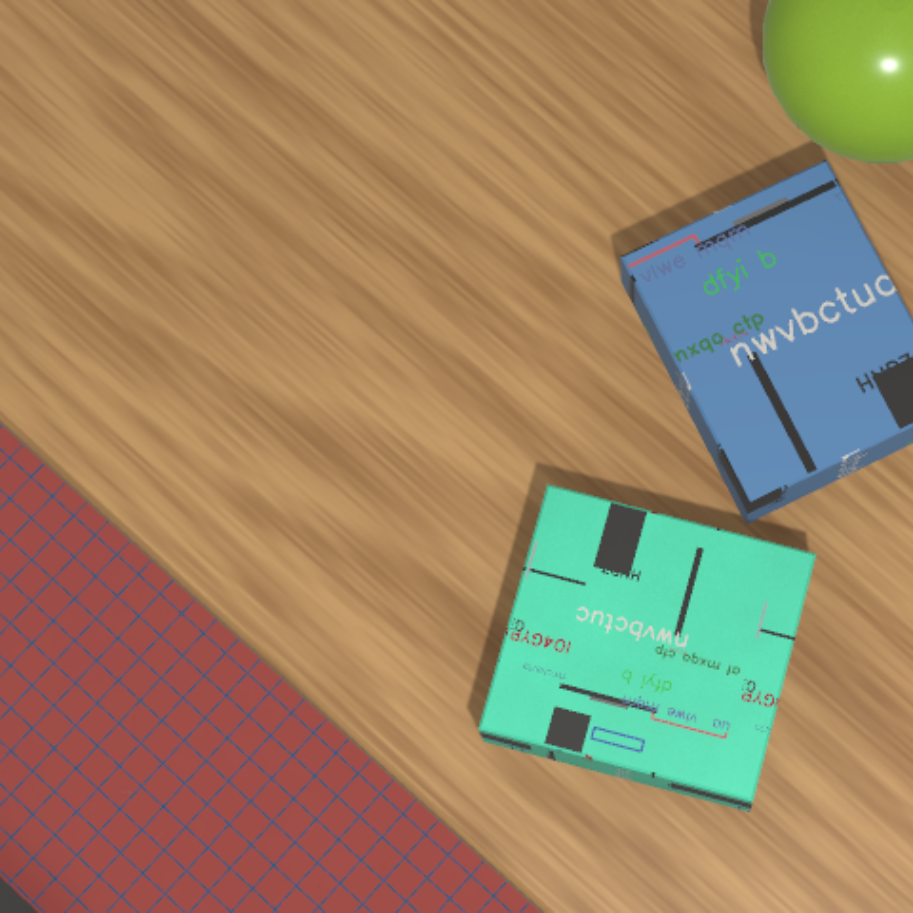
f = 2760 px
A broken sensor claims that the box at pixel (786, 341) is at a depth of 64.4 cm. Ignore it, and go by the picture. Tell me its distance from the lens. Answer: Approx. 82.5 cm
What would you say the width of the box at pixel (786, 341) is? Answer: Approx. 7.2 cm
